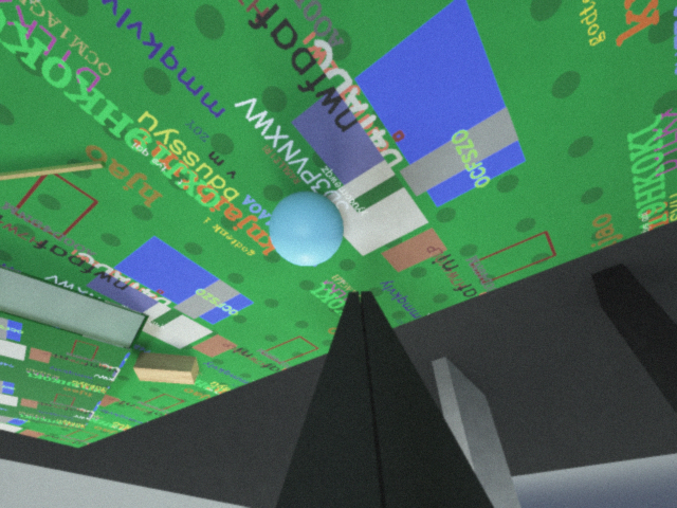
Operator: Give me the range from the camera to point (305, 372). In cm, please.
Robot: 186
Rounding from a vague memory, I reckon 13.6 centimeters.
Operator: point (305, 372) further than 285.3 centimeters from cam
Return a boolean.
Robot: False
